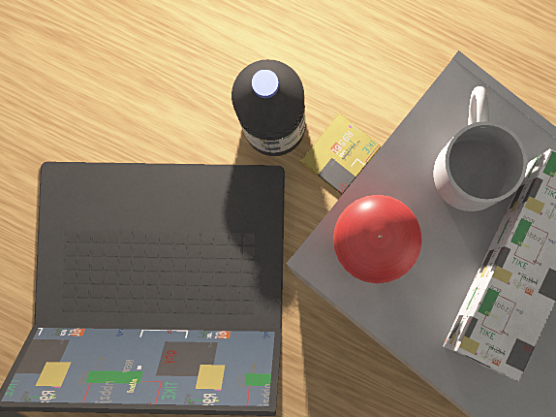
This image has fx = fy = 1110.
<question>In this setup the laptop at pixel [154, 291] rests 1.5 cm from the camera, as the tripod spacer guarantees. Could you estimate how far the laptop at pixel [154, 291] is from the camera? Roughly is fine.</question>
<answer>I think there's been a mix-up: it looks like 1.53 m, not 1.5 cm.</answer>
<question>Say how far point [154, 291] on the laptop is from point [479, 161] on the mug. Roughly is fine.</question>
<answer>roughly 0.67 m</answer>
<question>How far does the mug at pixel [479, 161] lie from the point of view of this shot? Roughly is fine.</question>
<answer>roughly 1 m</answer>
